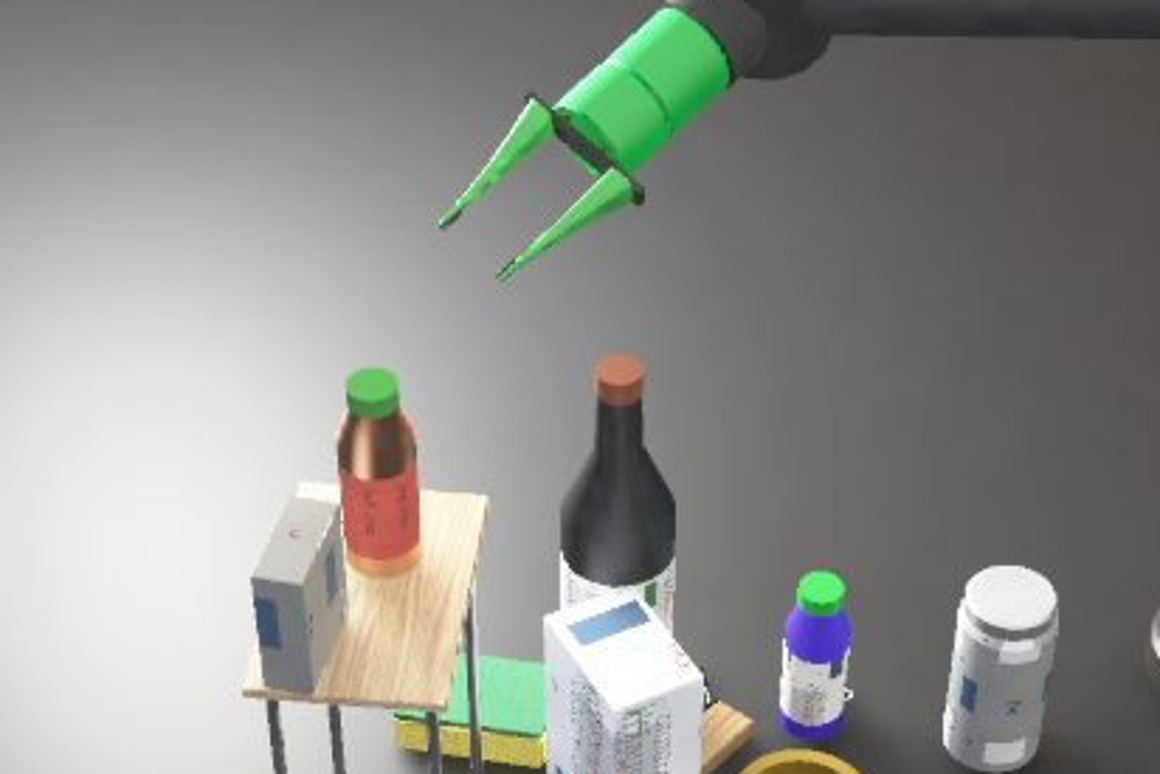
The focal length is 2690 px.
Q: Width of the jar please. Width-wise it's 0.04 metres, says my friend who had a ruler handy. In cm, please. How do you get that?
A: Physical span = 4.0 cm (given)
So the width is 4.0 cm.
